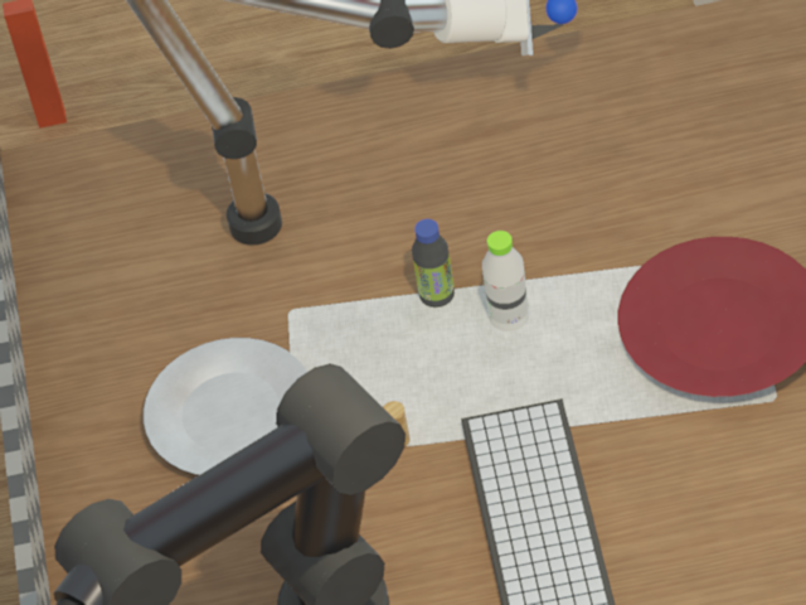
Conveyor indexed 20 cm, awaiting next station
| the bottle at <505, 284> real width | 5 cm |
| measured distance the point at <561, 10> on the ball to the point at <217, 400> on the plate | 66 cm |
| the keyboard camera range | 323 cm |
